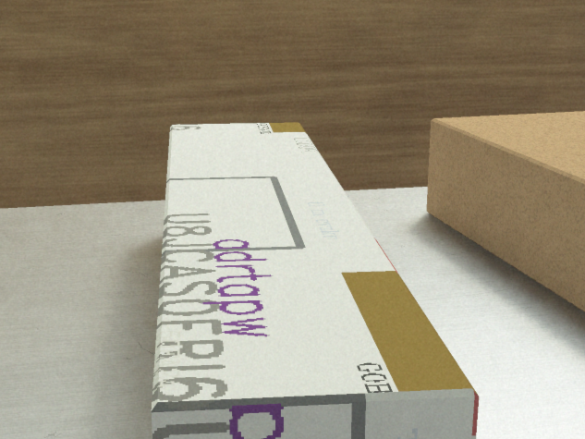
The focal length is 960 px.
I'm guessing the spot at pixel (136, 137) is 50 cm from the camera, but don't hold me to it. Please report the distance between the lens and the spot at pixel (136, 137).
approx. 60.1 cm

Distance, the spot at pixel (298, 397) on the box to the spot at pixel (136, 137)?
approx. 49.5 cm

